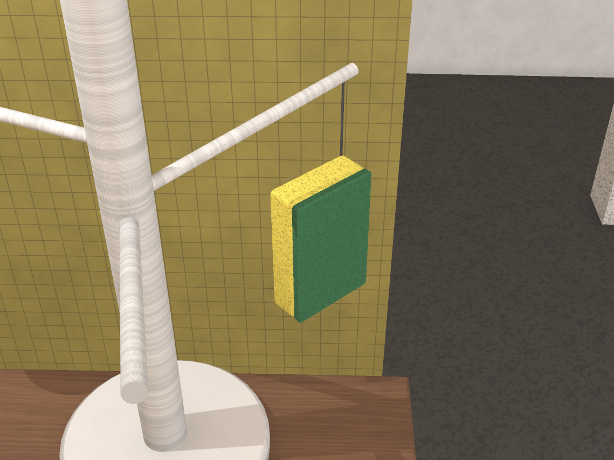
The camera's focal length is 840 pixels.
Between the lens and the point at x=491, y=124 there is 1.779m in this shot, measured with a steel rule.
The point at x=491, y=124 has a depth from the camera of 1.779m.
